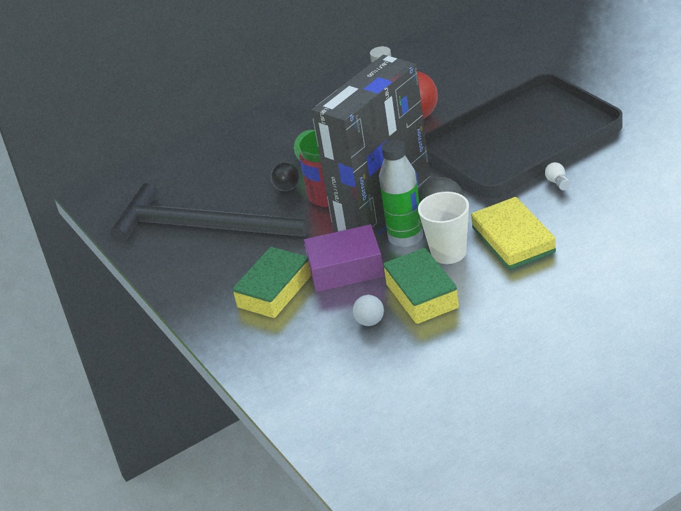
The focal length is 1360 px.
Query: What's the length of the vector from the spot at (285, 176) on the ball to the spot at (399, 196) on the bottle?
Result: Approx. 0.23 metres.
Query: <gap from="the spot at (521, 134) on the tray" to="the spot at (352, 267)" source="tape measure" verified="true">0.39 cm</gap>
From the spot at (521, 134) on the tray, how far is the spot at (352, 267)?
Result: It looks closer to 0.39 metres, so I'd double-check that 0.39 cm.
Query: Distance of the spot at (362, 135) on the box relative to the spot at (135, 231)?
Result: Approx. 0.4 metres.
